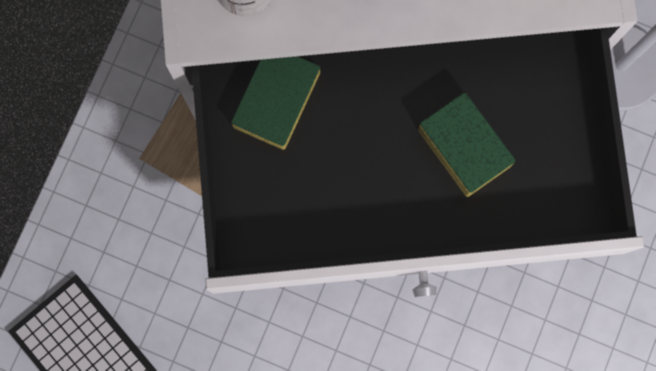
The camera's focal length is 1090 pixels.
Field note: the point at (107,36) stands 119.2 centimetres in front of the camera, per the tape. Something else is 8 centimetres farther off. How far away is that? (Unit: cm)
127.2 centimetres
